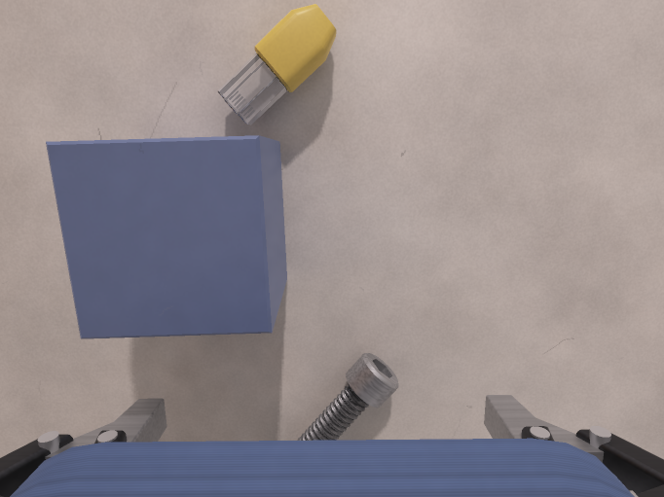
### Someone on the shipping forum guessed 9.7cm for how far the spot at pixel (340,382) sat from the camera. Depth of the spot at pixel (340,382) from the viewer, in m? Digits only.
0.146

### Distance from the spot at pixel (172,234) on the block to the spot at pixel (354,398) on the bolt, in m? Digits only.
0.081

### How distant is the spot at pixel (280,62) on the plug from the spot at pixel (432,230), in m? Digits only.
0.068

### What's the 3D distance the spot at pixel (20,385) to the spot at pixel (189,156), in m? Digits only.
0.119

